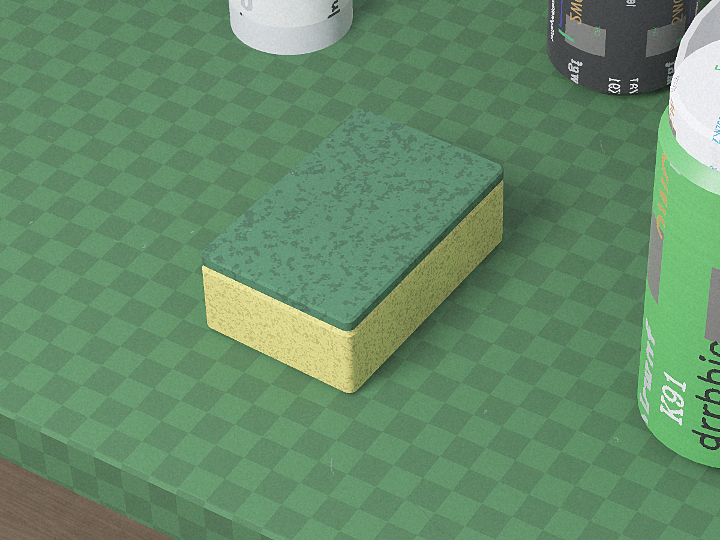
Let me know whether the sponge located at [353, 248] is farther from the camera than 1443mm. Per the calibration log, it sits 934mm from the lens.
No.
